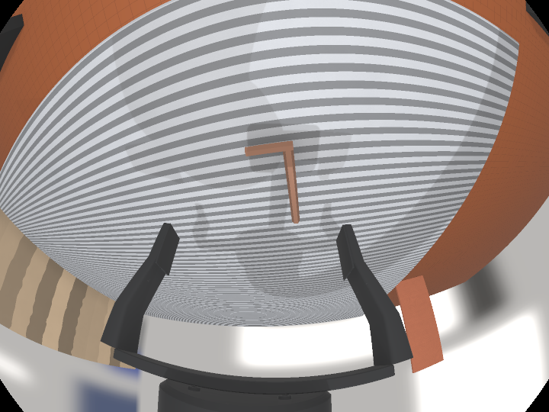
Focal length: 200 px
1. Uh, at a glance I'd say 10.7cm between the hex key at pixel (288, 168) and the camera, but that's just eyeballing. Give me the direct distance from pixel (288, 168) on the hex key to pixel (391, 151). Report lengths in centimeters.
They're about 8.3cm apart.
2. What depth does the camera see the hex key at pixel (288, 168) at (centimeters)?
Maybe 14.2cm.
